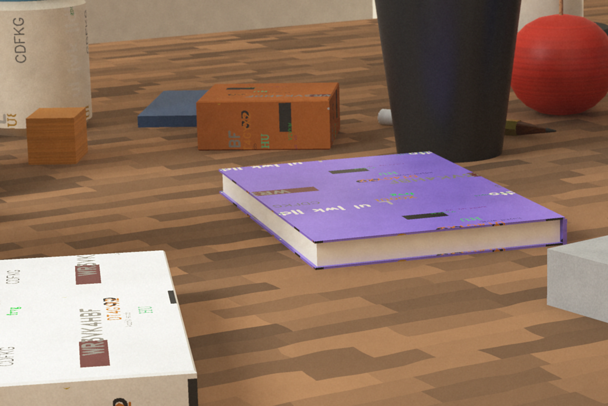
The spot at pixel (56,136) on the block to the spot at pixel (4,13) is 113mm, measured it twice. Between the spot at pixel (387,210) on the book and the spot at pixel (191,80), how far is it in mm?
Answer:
514mm
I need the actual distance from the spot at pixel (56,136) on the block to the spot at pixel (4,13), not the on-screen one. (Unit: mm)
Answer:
113mm
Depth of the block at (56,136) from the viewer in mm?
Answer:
974mm
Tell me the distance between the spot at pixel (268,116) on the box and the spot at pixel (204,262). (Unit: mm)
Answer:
256mm
